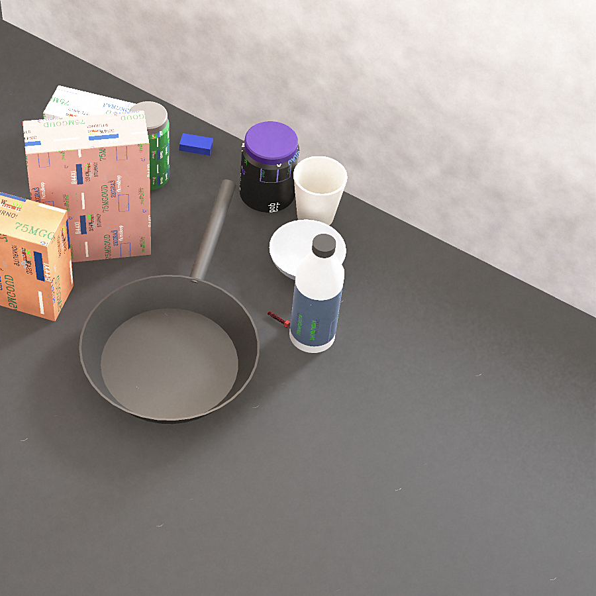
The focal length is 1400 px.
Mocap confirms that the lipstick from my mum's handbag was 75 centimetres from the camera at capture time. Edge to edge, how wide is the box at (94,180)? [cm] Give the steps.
Depth ~ 188.8 cm
Endpoints: (30, 193), (149, 182)
Span in pixels = sqrt((149 - 30)**2 + (193 - 182)**2) = 120 px
Physical span = depth * span in pixels / focal length = 188.8 * 120 / 1400 = 16.2 cm
